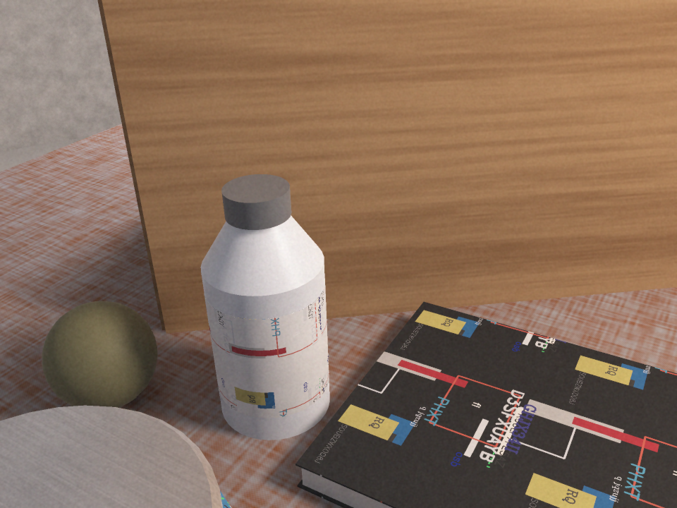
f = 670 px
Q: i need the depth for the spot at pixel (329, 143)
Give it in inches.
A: 14.3 in
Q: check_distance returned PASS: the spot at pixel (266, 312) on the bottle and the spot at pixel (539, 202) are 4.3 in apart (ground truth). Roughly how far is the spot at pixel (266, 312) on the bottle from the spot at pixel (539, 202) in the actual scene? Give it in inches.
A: 4.3 in
